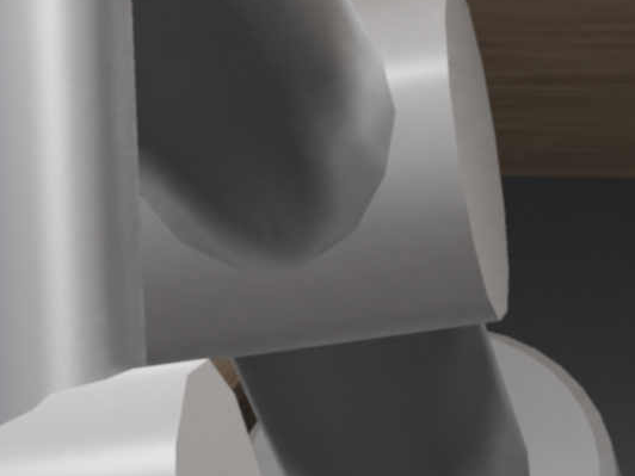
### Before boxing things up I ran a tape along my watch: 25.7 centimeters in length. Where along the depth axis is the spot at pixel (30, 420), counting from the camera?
58 centimeters

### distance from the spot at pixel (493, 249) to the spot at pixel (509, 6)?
17 centimeters

